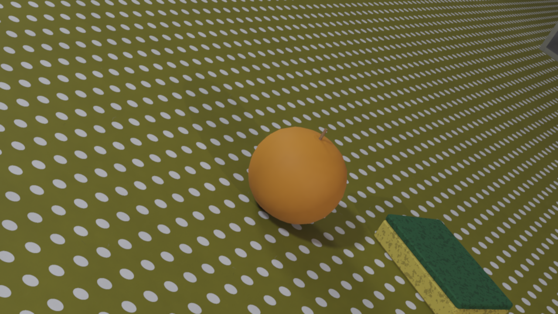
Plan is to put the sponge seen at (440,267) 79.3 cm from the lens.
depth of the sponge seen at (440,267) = 74.6 cm
